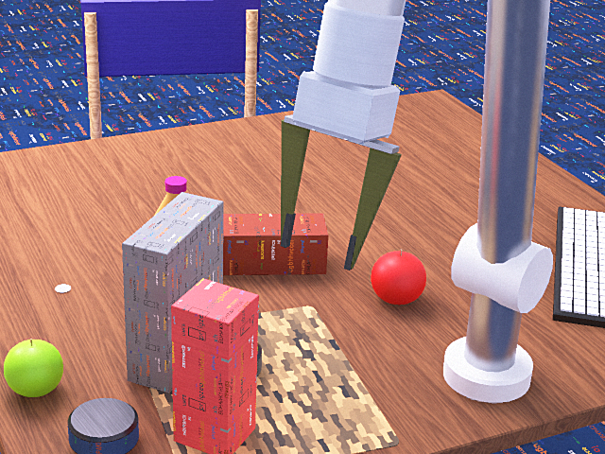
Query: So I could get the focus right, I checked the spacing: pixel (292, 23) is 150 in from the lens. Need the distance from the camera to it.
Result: 150 in
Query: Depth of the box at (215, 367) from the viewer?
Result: about 37.3 in
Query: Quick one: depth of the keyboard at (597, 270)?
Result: about 50.9 in
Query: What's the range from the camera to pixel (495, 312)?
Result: about 41.4 in
